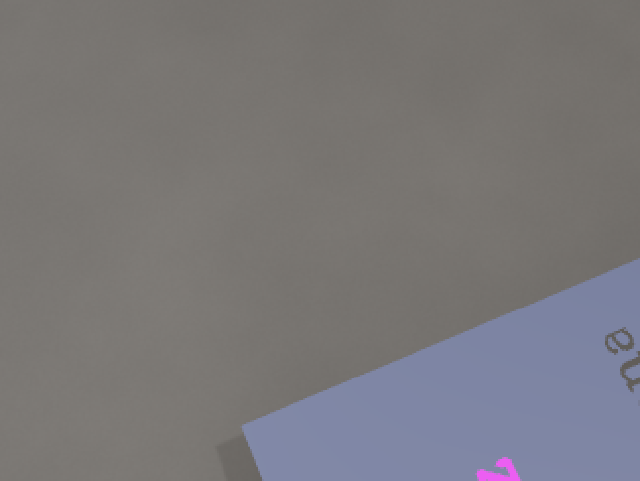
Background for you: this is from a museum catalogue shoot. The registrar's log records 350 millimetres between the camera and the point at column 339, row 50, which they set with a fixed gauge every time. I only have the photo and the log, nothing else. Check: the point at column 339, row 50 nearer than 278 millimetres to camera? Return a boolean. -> false
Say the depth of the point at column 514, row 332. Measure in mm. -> 265
